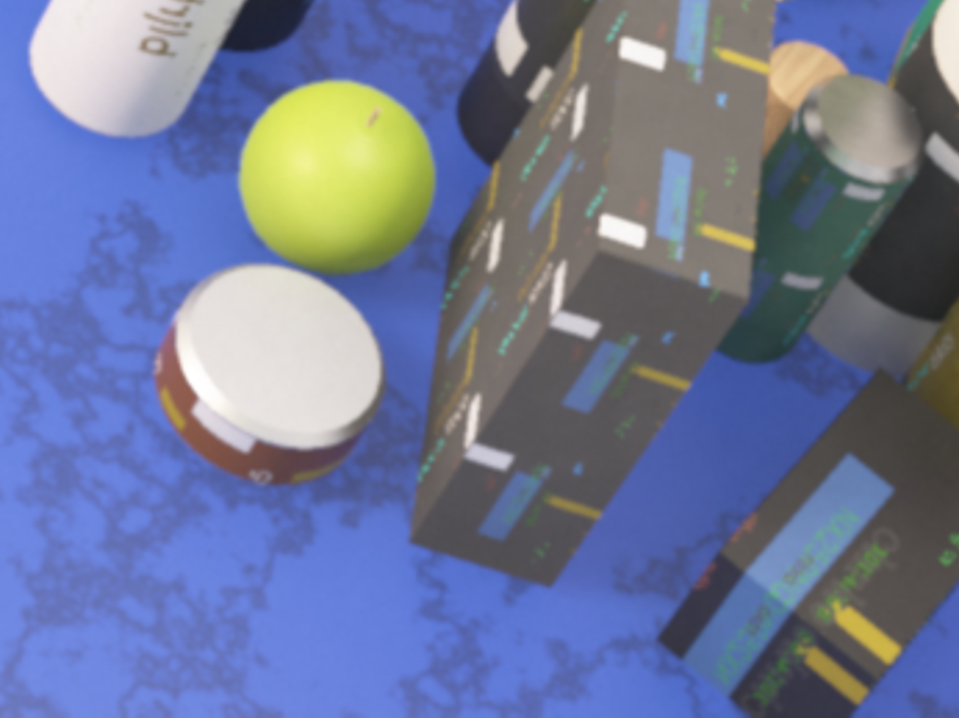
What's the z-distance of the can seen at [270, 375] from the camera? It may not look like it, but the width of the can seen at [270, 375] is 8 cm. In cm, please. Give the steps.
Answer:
Real span ≈ 8.0 cm, as given
Opposite edges: (174, 318), (362, 431)
Apparent span = √((362 − 174)² + (431 − 318)²) = 219 px
Focal length ≈ 5980 px
Depth = focal length × real span ÷ apparent span = 5980 × 8.0 ÷ 219 = 218.4 cm
